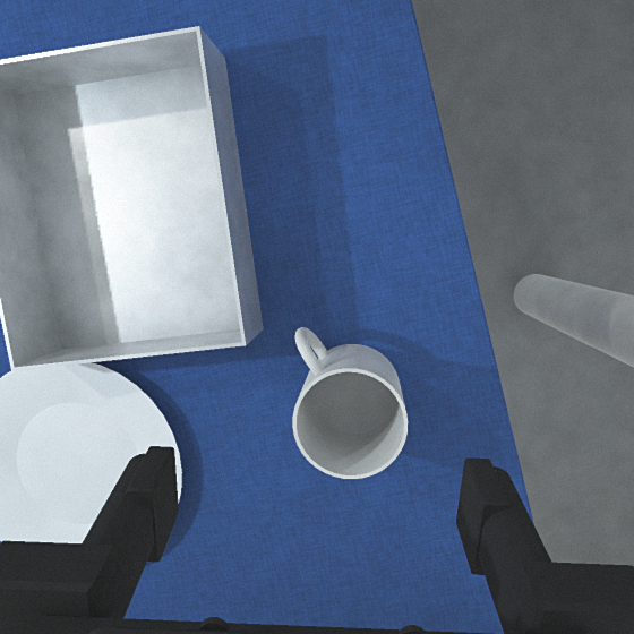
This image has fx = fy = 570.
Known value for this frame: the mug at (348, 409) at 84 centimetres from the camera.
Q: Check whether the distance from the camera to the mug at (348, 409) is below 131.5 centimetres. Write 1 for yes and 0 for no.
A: 1
